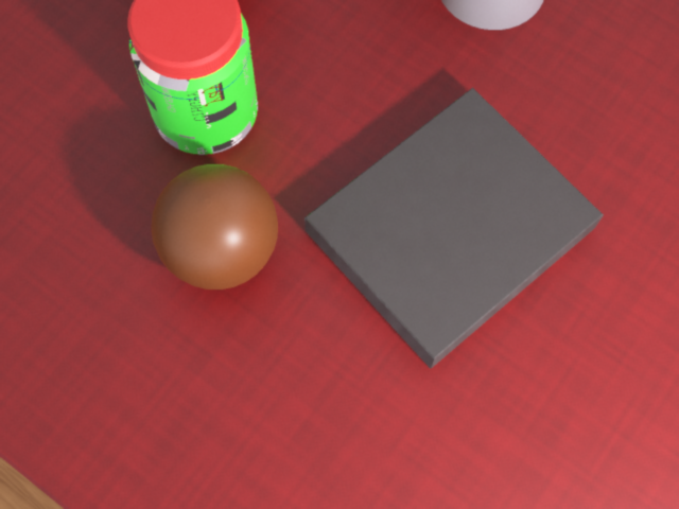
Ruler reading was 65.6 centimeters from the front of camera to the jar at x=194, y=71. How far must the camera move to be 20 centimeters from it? Going by the figure you gave, it's 45.6 centimeters.
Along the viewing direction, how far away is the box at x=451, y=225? Depth: 72 centimeters.
